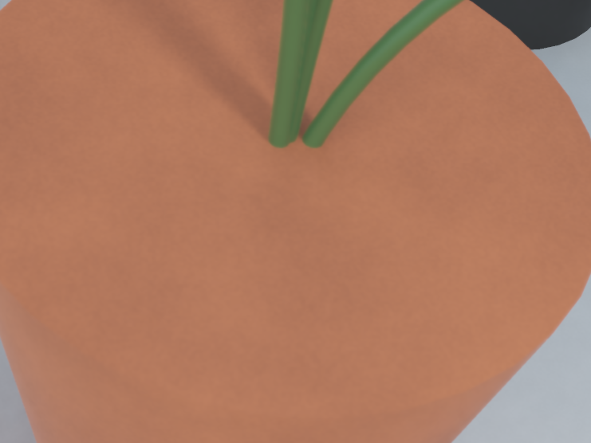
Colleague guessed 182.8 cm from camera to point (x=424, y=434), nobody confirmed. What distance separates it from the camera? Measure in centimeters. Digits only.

20.7

